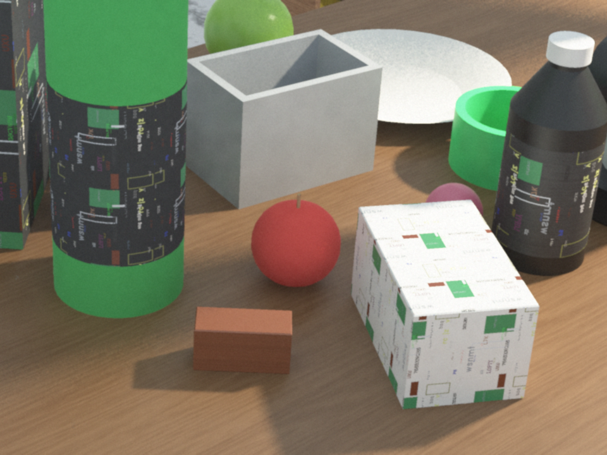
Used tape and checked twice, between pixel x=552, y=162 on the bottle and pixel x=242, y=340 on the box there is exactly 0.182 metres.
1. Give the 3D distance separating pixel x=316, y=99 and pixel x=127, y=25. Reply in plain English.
The segment joining pixel x=316, y=99 and pixel x=127, y=25 has a length of 0.187 metres.
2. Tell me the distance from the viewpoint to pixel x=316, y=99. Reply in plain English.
In camera coordinates, pixel x=316, y=99 has a depth of 0.783 metres.
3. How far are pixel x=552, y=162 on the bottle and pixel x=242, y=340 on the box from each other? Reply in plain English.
The direct distance between pixel x=552, y=162 on the bottle and pixel x=242, y=340 on the box works out to 0.182 metres.
